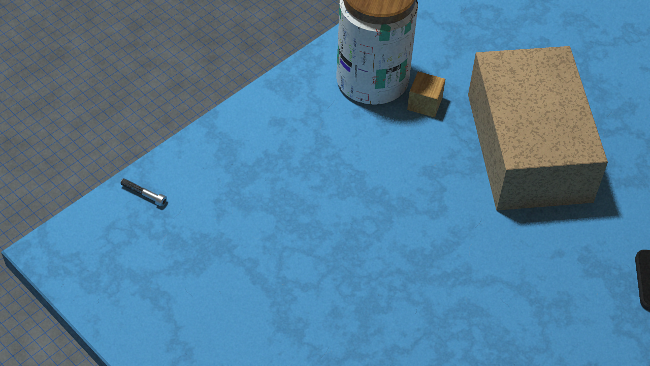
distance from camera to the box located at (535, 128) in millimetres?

1204 mm

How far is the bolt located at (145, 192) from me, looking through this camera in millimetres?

1221 mm

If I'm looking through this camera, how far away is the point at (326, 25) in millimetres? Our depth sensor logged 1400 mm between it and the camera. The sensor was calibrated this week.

1400 mm

